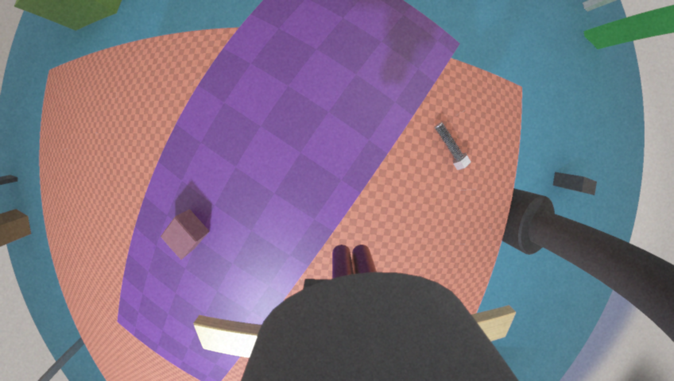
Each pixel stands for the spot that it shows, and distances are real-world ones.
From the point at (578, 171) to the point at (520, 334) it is 149 centimetres.
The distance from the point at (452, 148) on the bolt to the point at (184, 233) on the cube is 30 centimetres.
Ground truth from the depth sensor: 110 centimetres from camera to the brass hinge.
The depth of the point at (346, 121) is 25 centimetres.
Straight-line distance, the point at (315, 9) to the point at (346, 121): 14 centimetres.
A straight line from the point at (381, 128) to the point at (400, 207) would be 9 centimetres long.
